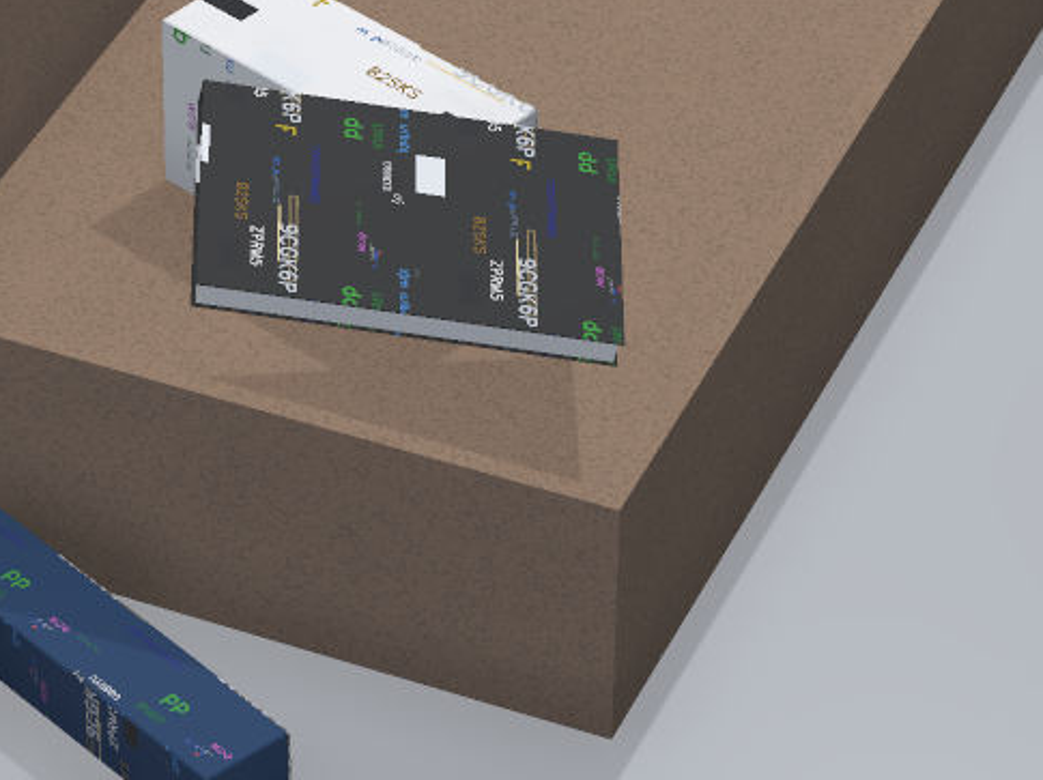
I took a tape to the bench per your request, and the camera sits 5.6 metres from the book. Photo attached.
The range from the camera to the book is 5.6 metres.
